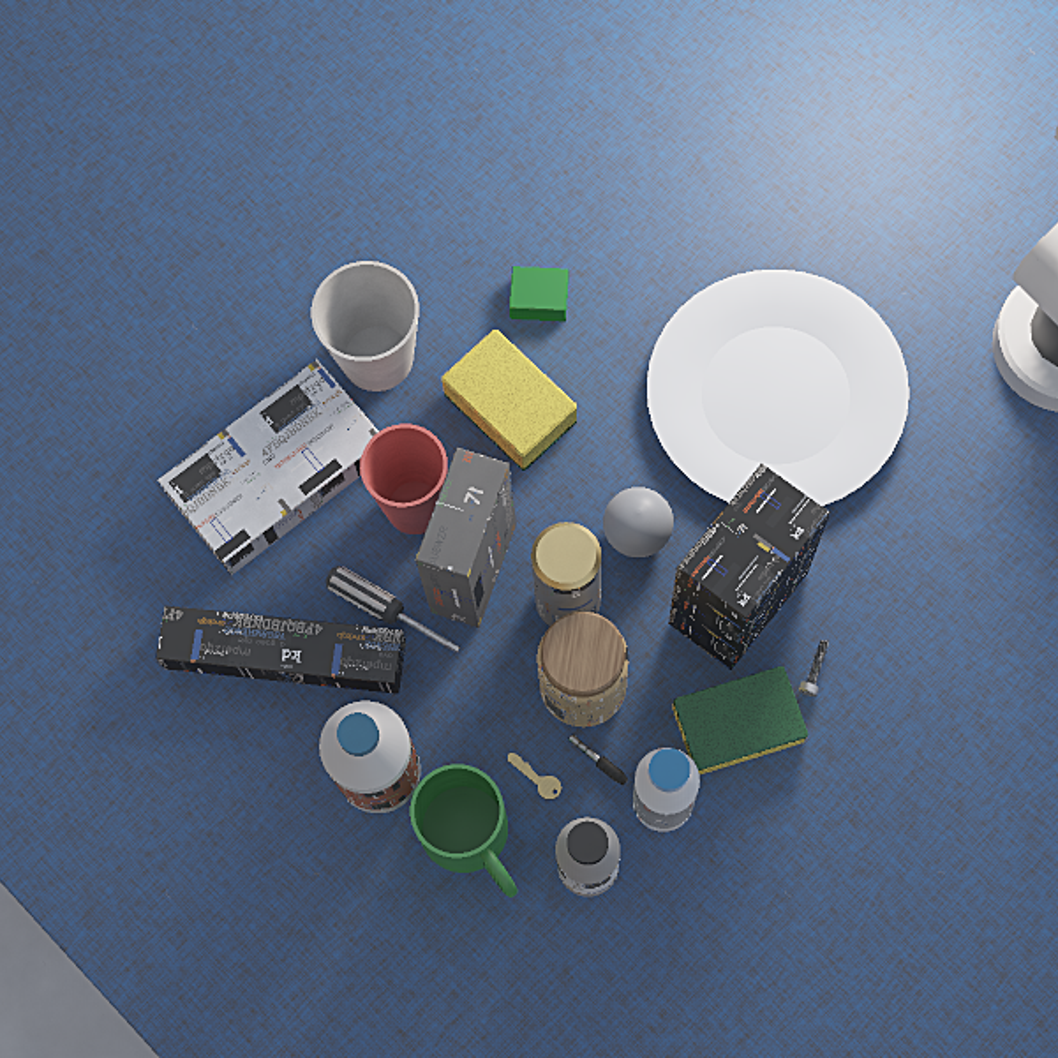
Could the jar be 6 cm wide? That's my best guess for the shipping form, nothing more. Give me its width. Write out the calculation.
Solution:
Depth ≈ 150.8 cm
Opposite edges: (538, 669), (626, 669)
Size in the image = 626 - 538 = 88 px
Focal length ≈ 2020 px
True size = depth · size in the image / focal length = 150.8 · 88 / 2020 = 6.6 cm
